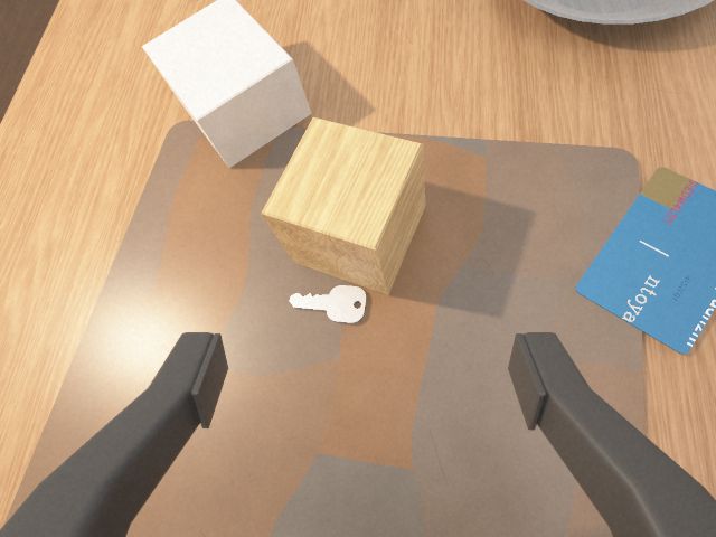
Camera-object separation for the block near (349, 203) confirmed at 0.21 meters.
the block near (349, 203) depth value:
0.21 meters
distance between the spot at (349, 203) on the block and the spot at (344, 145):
0.031 meters
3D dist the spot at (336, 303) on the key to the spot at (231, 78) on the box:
0.138 meters
